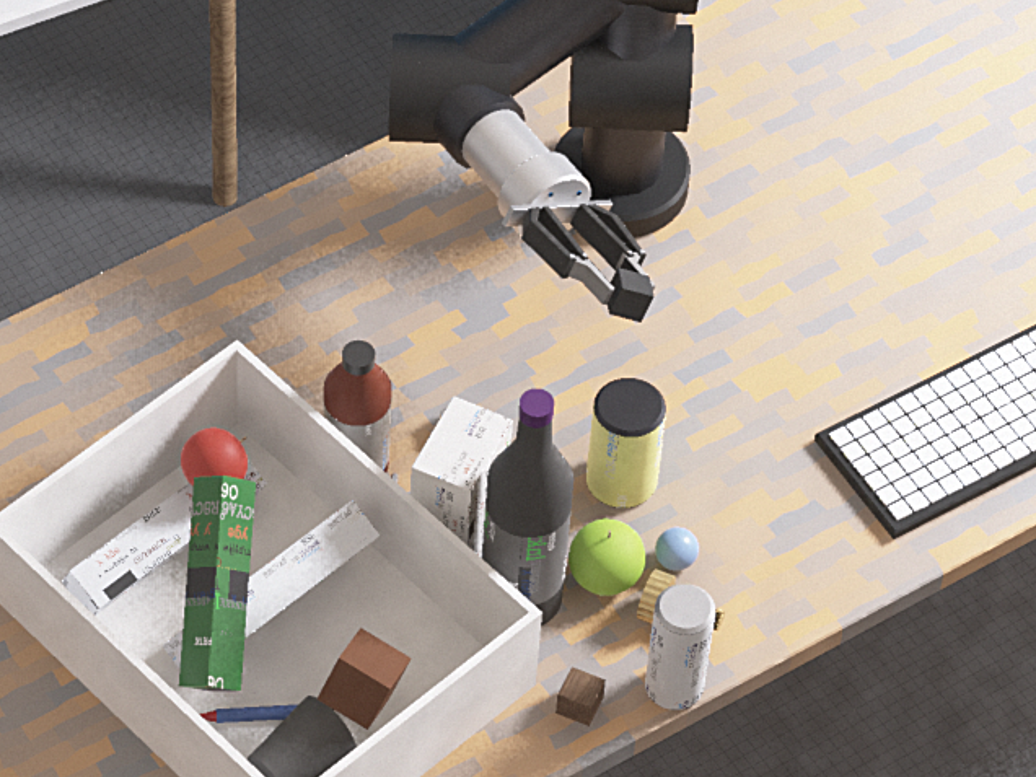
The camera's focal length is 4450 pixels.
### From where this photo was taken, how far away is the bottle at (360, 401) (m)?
4.01 m

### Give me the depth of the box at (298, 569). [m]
3.95 m

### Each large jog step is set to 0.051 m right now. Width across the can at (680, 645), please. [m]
0.05 m

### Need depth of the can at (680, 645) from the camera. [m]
3.89 m

